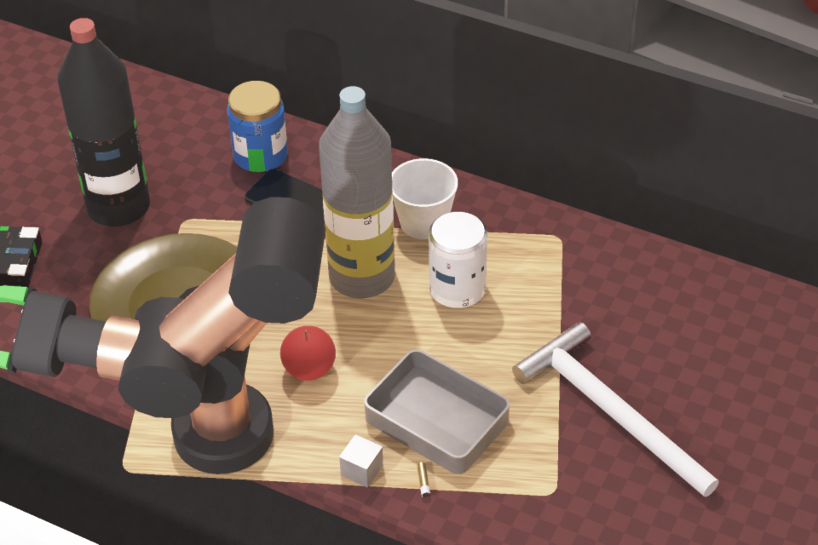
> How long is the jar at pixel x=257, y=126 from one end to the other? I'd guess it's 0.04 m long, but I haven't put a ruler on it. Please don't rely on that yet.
It comes to about 0.13 m.
